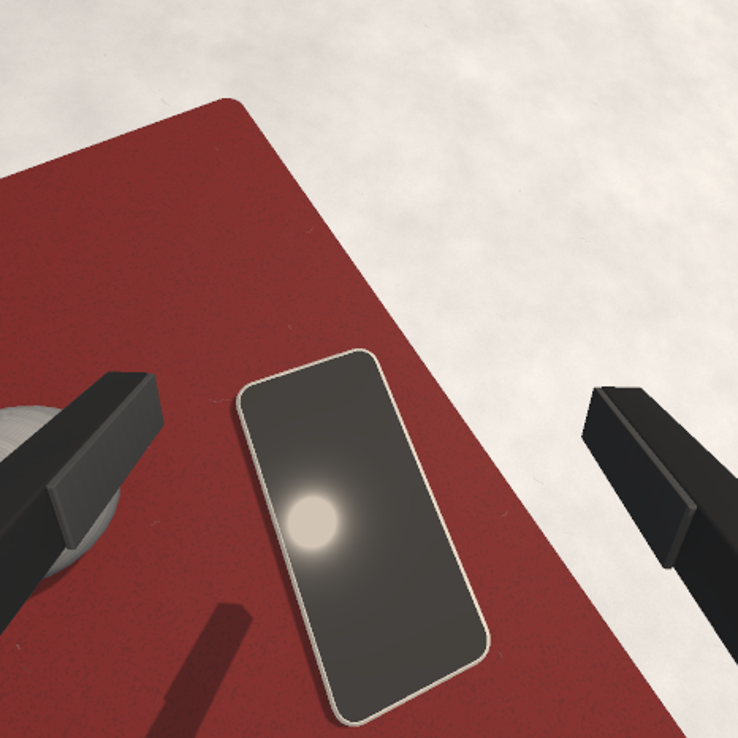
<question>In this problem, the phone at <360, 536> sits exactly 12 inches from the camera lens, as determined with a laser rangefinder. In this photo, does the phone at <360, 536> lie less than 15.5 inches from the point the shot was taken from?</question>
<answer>yep</answer>
